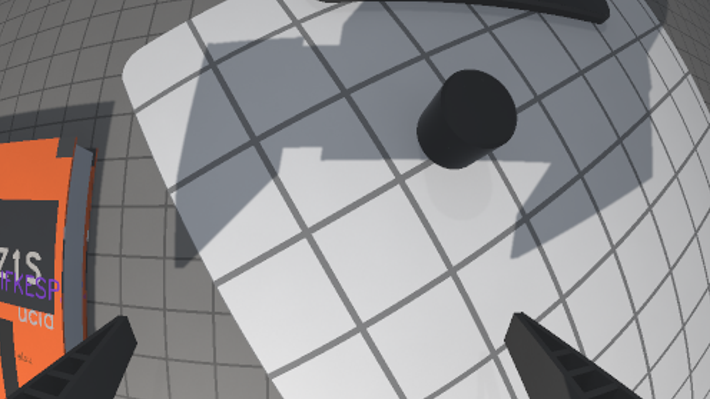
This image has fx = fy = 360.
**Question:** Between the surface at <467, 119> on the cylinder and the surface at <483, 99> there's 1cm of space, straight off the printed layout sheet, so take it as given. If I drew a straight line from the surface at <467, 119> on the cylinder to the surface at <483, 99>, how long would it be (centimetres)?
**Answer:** 1

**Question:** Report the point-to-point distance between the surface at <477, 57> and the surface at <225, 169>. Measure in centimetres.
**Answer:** 11.6

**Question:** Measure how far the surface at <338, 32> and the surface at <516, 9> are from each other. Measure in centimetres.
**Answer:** 9.5

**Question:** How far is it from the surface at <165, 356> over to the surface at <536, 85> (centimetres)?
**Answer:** 19.5

